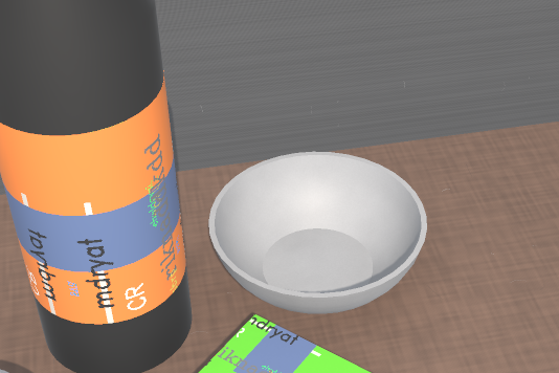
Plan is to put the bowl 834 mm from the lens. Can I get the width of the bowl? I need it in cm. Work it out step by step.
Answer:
Distance ~ 51.8 cm
Edge pixels: (209, 233), (425, 233)
Size in the image = 425 - 209 = 216 px
Focal length ~ 1000 px
True size = distance * size in the image / focal length = 51.8 * 216 / 1000 = 11.2 cm
